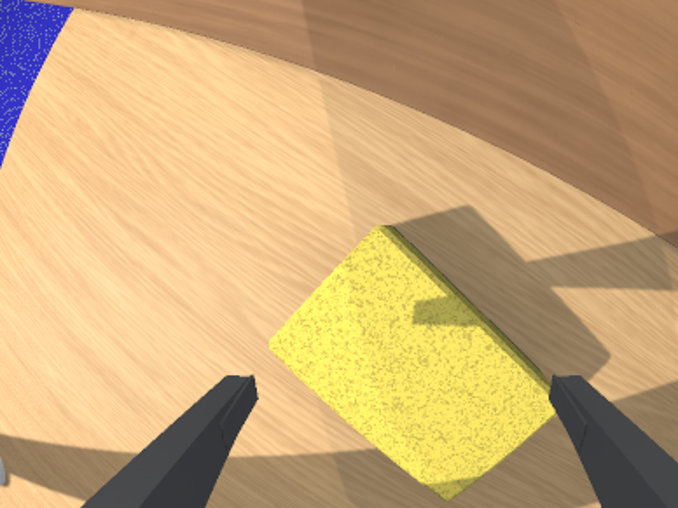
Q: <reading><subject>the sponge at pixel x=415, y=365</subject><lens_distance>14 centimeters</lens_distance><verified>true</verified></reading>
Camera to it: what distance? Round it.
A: 14 centimeters
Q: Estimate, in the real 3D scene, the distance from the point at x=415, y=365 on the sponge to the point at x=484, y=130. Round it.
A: 10 centimeters
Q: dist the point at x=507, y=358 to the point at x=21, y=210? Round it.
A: 31 centimeters
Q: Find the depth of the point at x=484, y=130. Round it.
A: 16 centimeters
